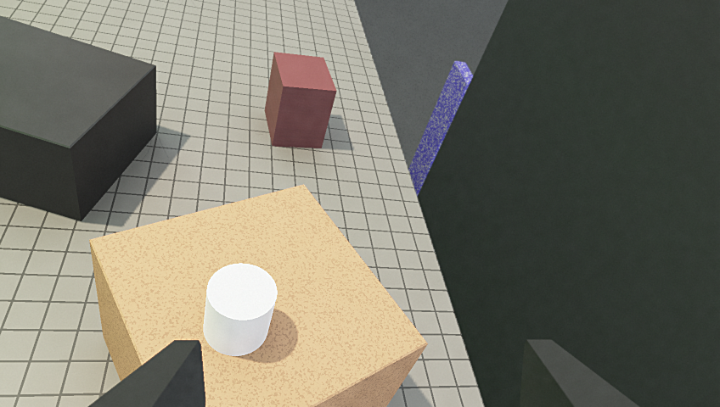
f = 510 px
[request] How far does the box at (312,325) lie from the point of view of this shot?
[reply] 0.238m
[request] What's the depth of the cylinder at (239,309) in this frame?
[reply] 0.202m
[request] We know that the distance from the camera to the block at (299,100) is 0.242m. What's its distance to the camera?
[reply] 0.242m
